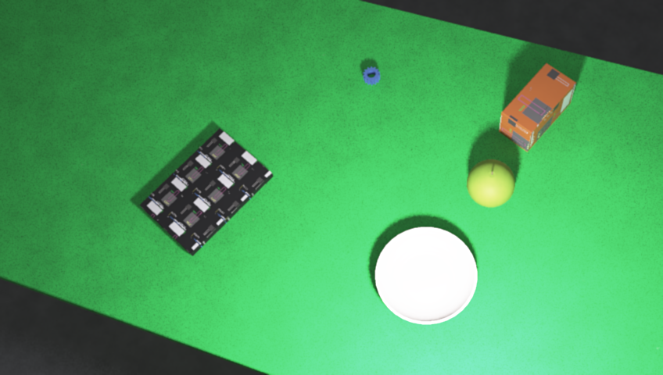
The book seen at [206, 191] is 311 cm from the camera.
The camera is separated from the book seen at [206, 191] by 311 cm.
